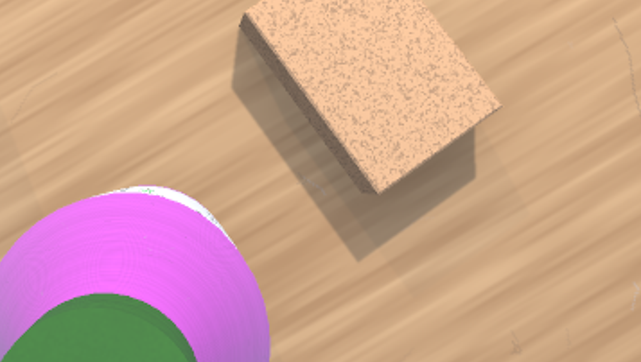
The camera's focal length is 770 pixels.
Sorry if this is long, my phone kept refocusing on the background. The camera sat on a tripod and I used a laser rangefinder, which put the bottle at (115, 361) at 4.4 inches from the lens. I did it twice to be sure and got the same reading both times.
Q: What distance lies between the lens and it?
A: 4.4 inches
